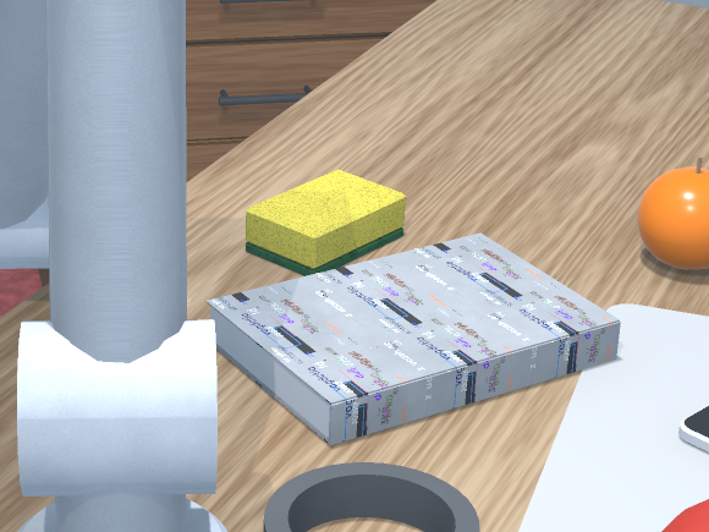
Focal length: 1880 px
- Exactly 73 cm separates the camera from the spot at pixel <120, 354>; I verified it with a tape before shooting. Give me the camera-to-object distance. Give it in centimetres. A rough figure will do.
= 73
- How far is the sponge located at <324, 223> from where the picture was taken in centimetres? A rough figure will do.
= 110
